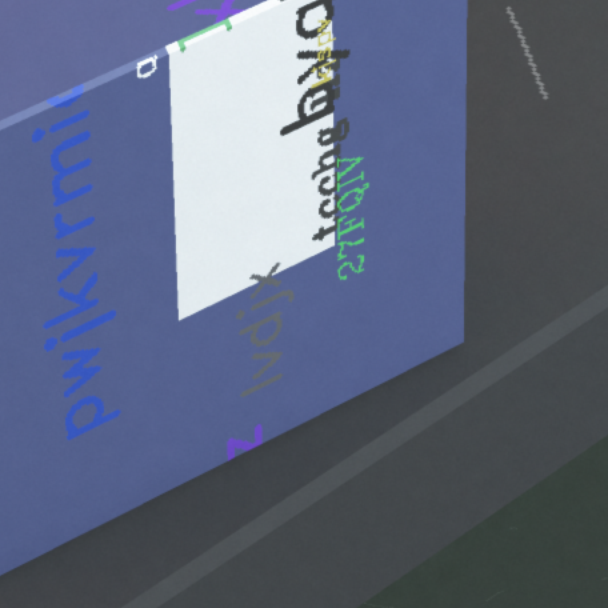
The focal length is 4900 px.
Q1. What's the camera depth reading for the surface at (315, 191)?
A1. 69 cm

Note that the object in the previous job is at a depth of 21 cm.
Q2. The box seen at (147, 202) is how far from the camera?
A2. 67 cm

